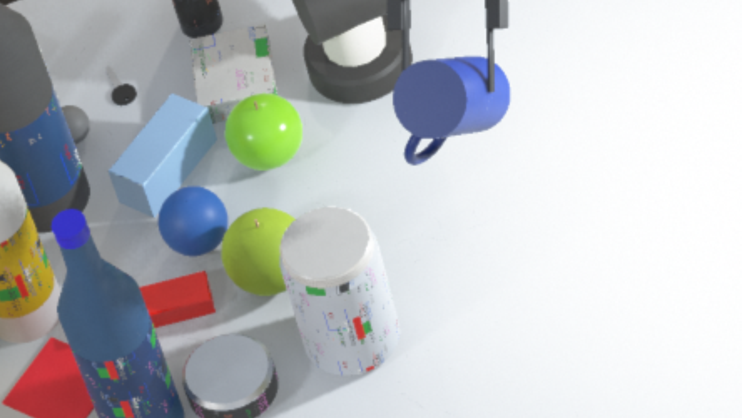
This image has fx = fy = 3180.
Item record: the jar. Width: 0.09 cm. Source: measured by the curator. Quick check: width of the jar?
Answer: That 0.09 cm doesn't fit this picture. I'd estimate 0.09 metres.
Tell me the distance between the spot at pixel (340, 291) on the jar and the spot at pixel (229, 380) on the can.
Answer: 0.15 metres.
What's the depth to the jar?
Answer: 2.8 metres.
